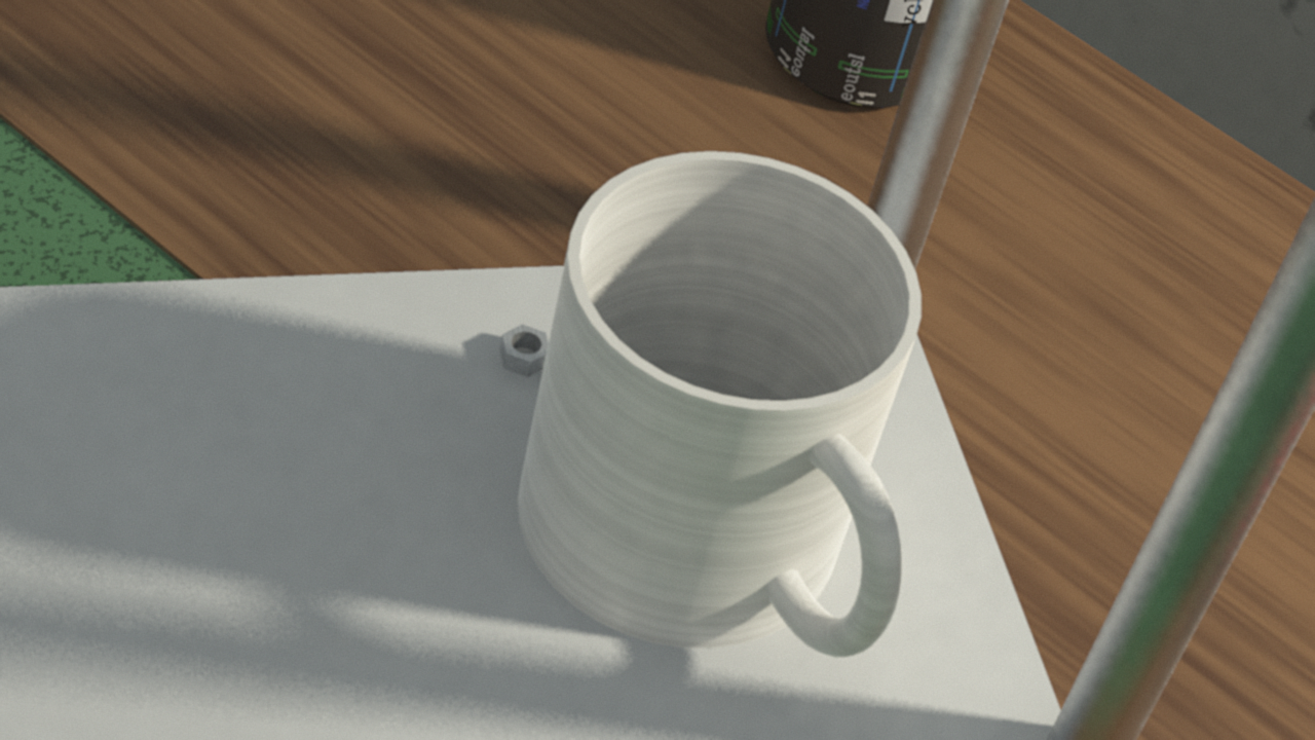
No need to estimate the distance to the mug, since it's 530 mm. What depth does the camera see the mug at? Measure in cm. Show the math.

Distance from the camera = 53.0 cm (given)
No estimate is needed, so the answer is 53.0 cm.
